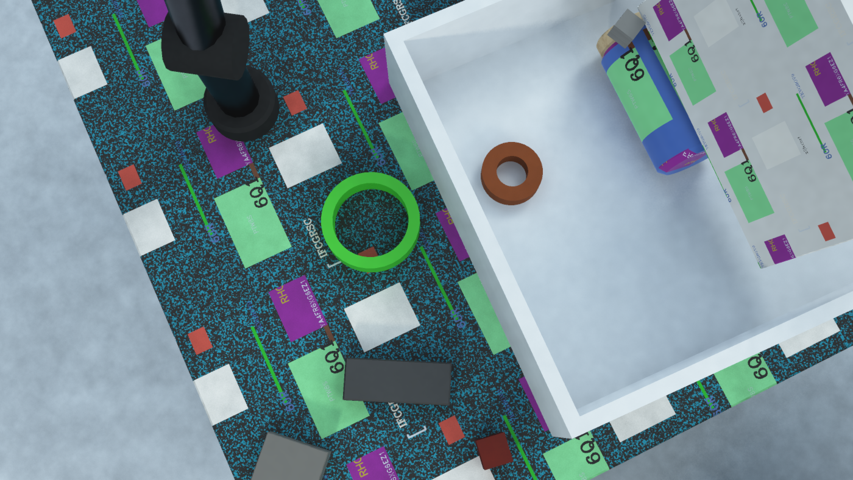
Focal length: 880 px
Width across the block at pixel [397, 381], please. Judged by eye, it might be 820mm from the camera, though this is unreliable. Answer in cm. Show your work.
Depth ~ 84.2 cm
Opposite edges: (396, 402), (398, 360)
Apparent size = sqrt((398 - 396)**2 + (402 - 360)**2) = 42 px
Real size = depth * apparent size / focal length = 84.2 * 42 / 880 = 4.0 cm
